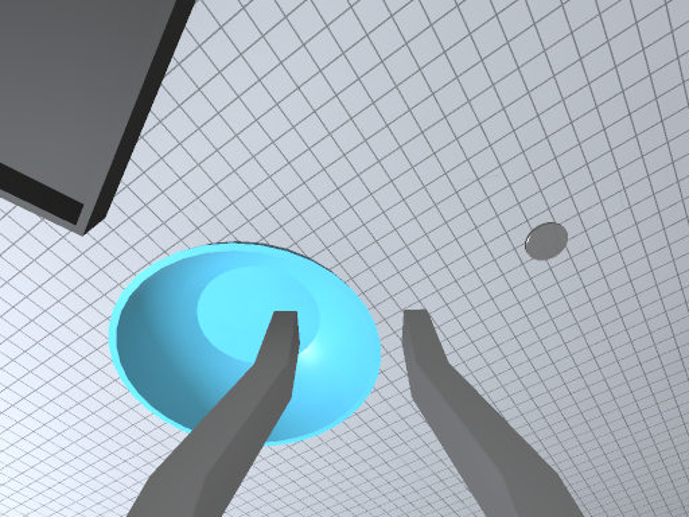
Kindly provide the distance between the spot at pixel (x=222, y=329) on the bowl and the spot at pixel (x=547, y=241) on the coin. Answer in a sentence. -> The spot at pixel (x=222, y=329) on the bowl and the spot at pixel (x=547, y=241) on the coin are 15.8 cm apart.
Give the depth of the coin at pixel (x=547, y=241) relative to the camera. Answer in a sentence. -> The distance from the camera to the coin at pixel (x=547, y=241) is 17.9 cm.
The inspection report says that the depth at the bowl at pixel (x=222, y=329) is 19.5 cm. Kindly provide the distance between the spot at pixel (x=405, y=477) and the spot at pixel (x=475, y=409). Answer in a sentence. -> Between the spot at pixel (x=405, y=477) and the spot at pixel (x=475, y=409), the distance is 18.3 cm.
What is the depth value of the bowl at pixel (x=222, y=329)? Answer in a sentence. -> The distance between the lens and the bowl at pixel (x=222, y=329) is 19.5 cm.
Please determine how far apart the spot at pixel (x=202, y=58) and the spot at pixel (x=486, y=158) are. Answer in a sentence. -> A straight line from the spot at pixel (x=202, y=58) to the spot at pixel (x=486, y=158) would be 11.4 cm long.
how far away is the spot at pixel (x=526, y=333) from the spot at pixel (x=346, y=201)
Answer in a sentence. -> The spot at pixel (x=346, y=201) and the spot at pixel (x=526, y=333) are 12.1 cm apart.
